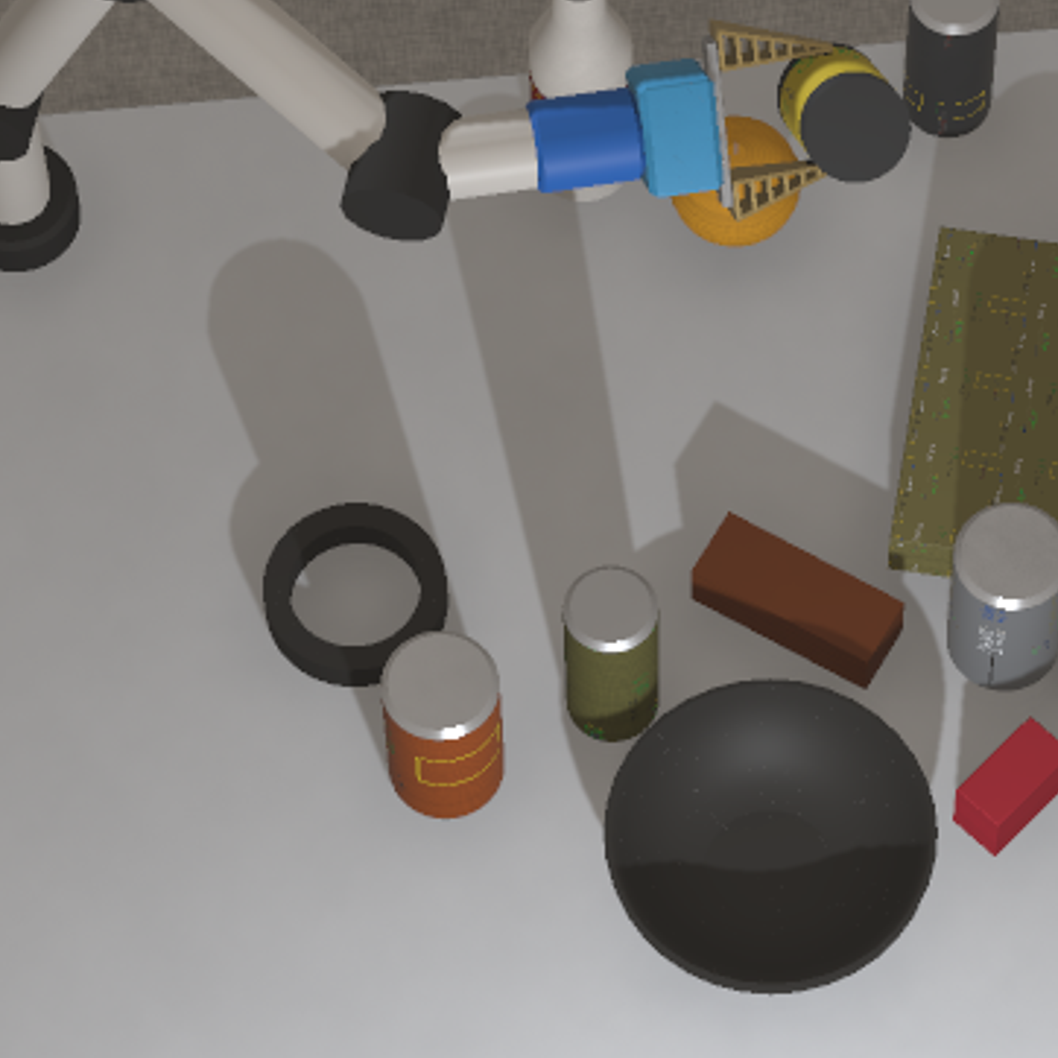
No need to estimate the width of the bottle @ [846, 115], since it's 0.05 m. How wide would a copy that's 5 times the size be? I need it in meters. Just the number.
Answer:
0.25
